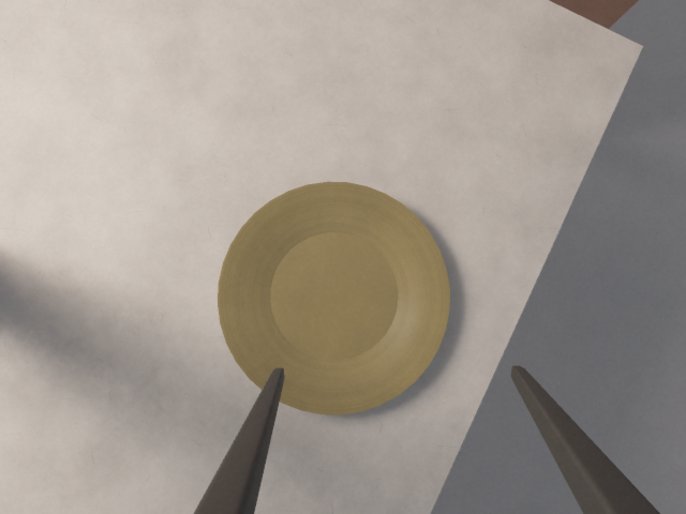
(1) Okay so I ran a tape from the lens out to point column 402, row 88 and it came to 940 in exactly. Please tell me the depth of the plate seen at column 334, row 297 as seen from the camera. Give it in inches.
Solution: 16.4 in.
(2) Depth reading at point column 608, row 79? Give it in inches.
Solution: 17.5 in.
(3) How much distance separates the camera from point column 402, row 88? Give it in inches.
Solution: I think there's been a mix-up: it looks like 17.2 in, not 940 in.
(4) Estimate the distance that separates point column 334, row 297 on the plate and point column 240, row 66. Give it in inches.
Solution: 9.8 in.
